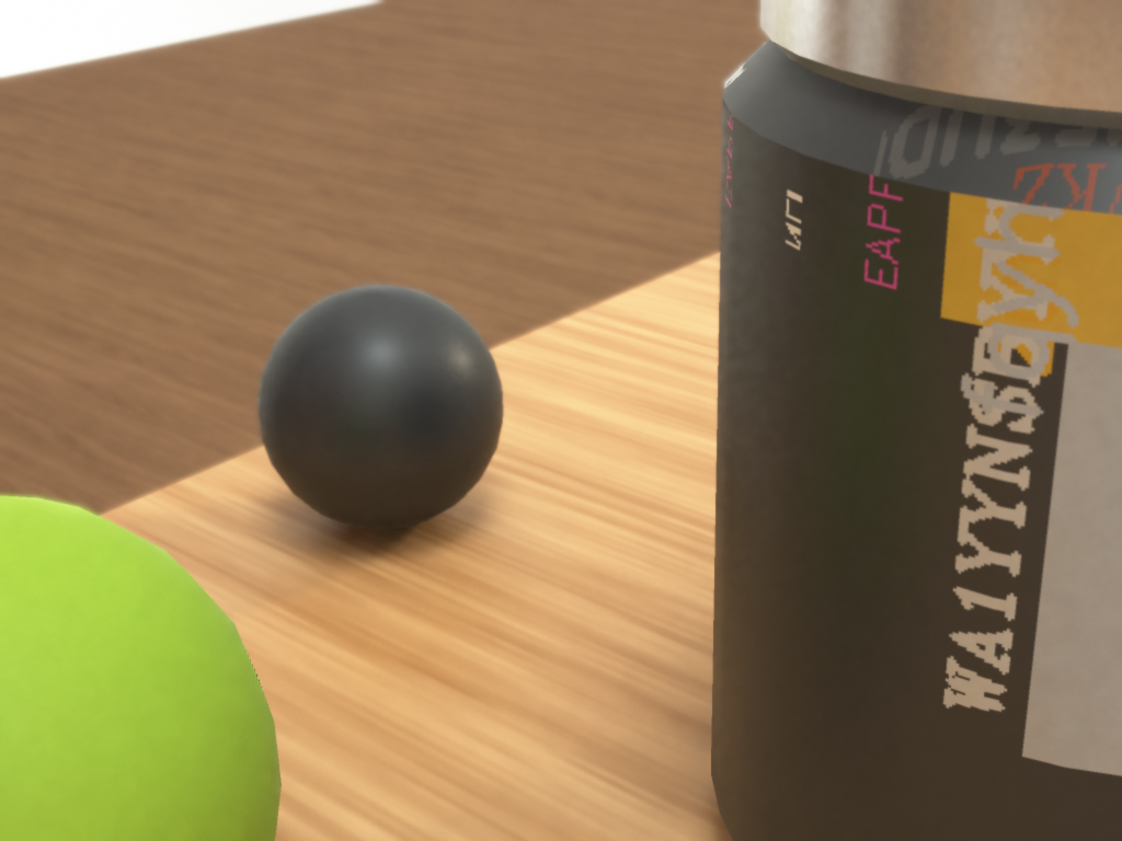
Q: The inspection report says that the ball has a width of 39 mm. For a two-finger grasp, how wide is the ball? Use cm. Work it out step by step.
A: True span = 3.9 cm (from the question)
Answer: 3.9 cm
